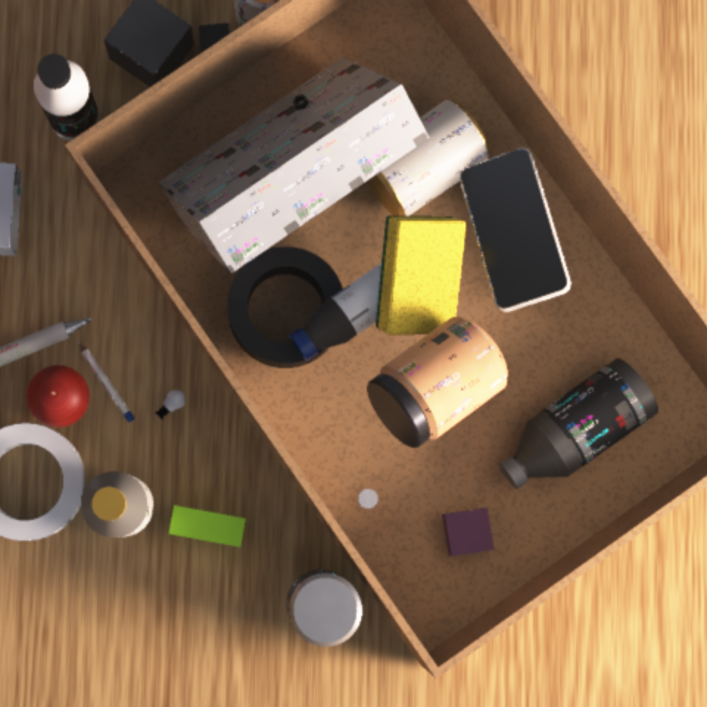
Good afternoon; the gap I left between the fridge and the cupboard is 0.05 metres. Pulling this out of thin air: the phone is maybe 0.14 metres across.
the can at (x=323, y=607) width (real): 0.07 metres
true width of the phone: 0.07 metres
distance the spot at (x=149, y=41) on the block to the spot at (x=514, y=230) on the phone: 0.4 metres
